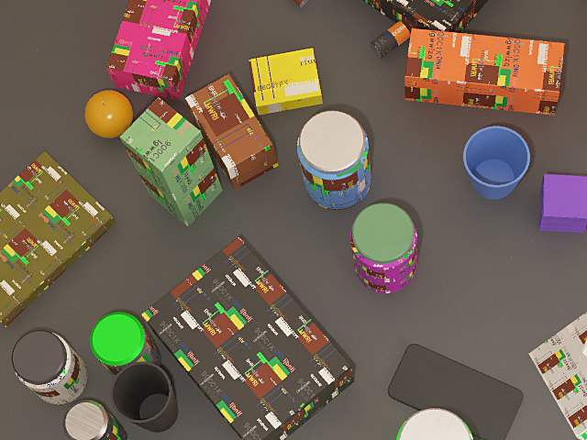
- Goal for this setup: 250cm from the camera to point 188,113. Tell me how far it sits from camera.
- 189cm
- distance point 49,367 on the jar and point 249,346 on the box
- 24cm
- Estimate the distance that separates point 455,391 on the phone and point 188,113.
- 52cm
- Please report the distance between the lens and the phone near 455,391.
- 172cm
